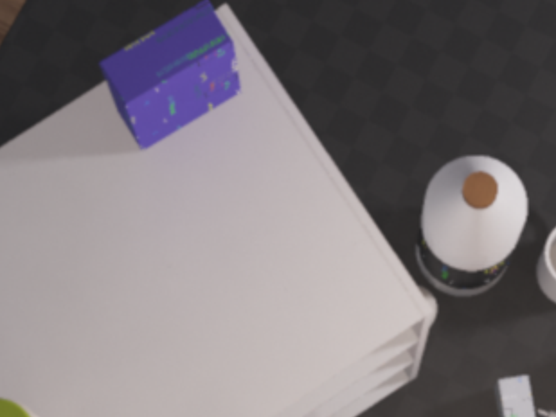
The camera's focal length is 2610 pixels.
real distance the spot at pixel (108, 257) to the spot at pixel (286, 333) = 0.15m
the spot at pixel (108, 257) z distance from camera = 2.04m
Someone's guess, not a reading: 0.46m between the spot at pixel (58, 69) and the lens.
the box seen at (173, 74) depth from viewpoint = 1.9m
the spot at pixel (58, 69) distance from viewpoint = 2.52m
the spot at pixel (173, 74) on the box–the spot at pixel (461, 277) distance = 0.55m
